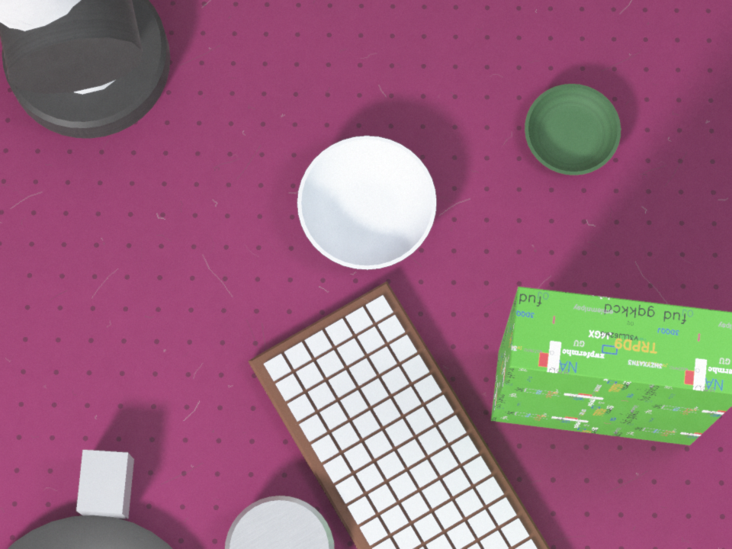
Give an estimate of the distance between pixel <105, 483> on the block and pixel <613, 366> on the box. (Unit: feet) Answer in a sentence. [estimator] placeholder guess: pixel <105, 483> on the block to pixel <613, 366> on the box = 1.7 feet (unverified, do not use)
Measured in 3D, the distance from pixel <105, 483> on the block to pixel <613, 366> on the box is 1.4 feet.
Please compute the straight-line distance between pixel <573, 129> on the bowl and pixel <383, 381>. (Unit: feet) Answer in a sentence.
The segment joining pixel <573, 129> on the bowl and pixel <383, 381> has a length of 0.9 feet.
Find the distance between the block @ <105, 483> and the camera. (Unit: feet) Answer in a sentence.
The depth of the block @ <105, 483> is 4.7 feet.
